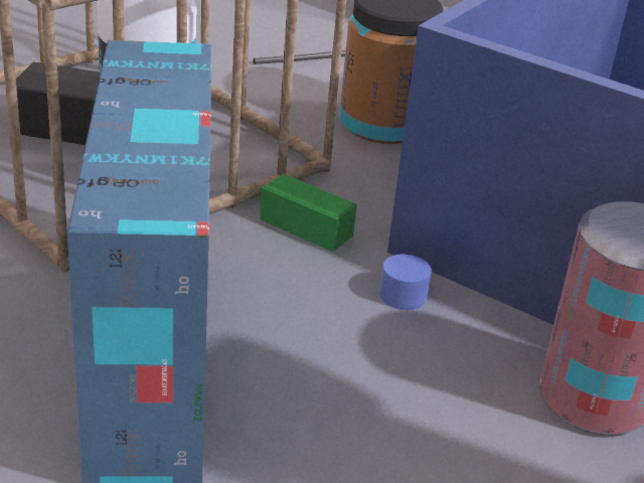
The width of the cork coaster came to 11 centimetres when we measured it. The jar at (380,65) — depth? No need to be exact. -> roughly 86 centimetres
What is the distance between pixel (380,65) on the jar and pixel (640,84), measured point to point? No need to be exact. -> roughly 30 centimetres
